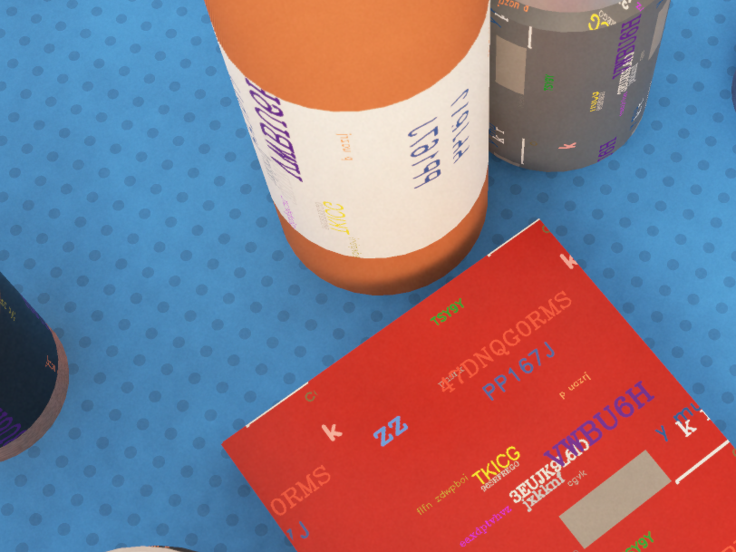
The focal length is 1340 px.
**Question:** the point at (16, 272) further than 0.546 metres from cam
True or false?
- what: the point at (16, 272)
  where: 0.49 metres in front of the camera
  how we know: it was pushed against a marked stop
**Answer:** false

